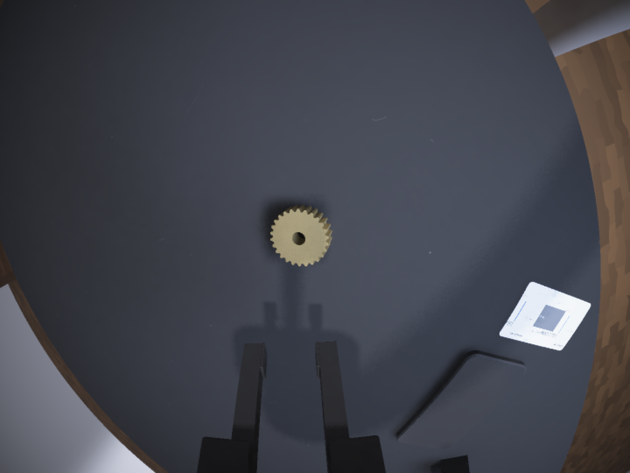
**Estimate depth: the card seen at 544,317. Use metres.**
Somewhere near 0.18 m.

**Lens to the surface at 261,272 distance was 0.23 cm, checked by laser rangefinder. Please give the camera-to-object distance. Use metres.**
It looks closer to 0.23 m, so I'd double-check that 0.23 cm.

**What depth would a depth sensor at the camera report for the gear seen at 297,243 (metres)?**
Roughly 0.2 m.

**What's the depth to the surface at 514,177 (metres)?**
Close to 0.16 m.

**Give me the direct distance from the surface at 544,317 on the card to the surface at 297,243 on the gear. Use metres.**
My estimate is 0.22 m.

